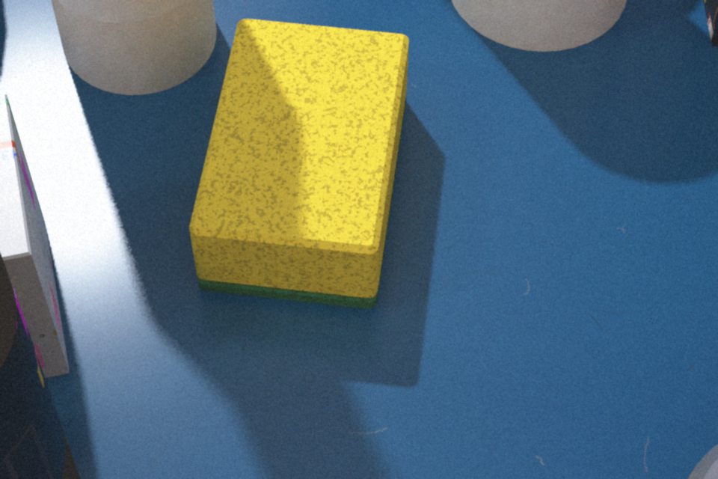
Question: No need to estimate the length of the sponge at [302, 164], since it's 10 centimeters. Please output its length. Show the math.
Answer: Physical size = 10.0 cm (given)
Answer: 10.0 cm
